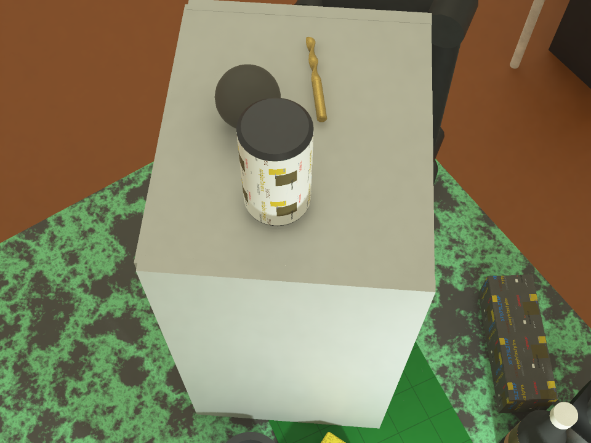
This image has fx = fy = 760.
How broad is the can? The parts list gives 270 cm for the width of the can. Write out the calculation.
270 cm can't be right, so I'll go by the picture.
Distance from the camera ≈ 66.3 cm
Edges: (239, 161), (311, 161)
Size in the image = 311 - 239 = 72 px
Actual size = distance from the camera · size in the image / focal length = 66.3 · 72 / 760 = 6.3 cm
